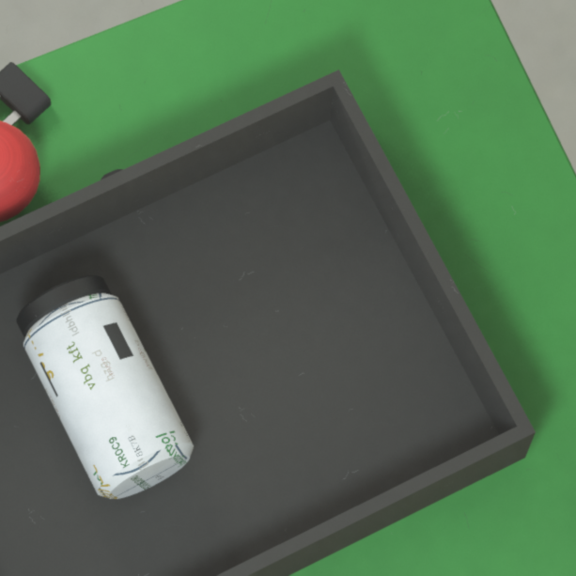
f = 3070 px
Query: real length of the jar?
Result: 0.16m.
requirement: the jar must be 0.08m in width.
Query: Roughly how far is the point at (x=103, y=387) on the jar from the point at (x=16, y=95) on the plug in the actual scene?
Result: 0.25m.
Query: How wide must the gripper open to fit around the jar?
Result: 0.07m.
